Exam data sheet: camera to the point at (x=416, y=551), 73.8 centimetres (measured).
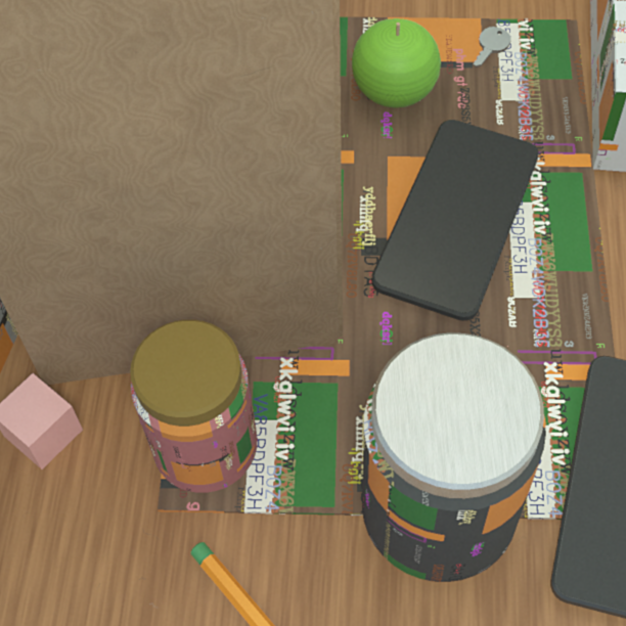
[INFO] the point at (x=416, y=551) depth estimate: 73.8 centimetres
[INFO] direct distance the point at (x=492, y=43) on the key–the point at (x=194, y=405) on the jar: 47.9 centimetres
